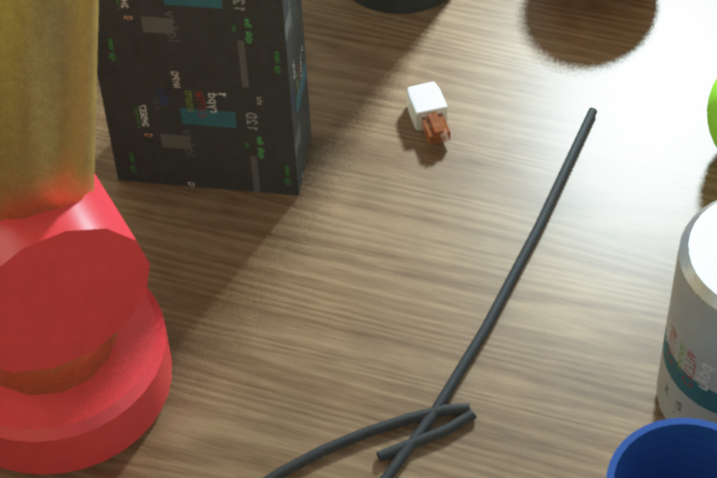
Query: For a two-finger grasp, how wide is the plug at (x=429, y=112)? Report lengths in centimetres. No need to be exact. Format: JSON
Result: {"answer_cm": 2}
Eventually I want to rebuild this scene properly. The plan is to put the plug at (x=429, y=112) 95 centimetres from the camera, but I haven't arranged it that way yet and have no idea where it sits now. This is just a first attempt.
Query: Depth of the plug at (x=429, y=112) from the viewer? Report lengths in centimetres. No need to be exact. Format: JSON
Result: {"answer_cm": 99}
